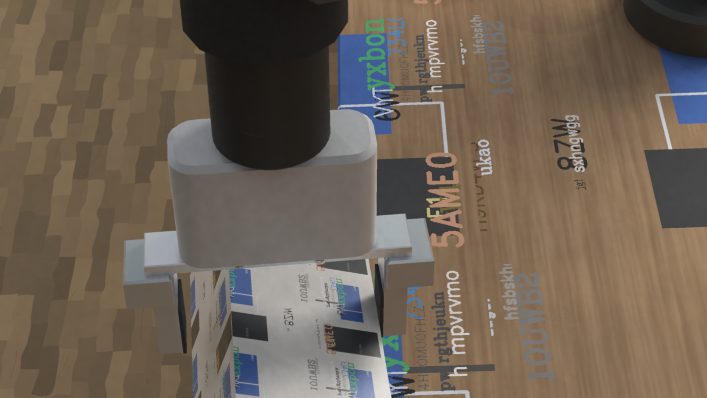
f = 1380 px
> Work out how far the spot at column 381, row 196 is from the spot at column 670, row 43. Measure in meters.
0.24 metres
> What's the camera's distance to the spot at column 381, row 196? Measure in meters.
0.87 metres
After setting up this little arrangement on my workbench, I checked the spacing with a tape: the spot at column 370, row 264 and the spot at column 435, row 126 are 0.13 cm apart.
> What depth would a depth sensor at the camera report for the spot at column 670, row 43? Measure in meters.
0.949 metres
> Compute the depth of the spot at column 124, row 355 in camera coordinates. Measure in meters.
1.607 metres
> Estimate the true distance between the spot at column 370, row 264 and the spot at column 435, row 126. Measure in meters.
Roughly 0.128 metres. The 0.13 cm figure must have the wrong number or unit.
